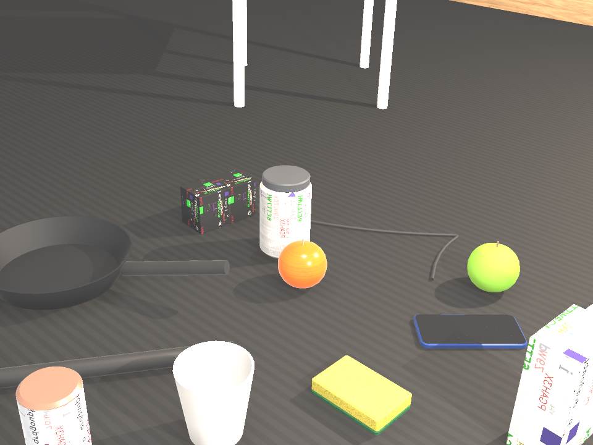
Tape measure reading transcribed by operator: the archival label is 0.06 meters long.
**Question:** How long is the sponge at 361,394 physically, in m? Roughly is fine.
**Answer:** 0.11

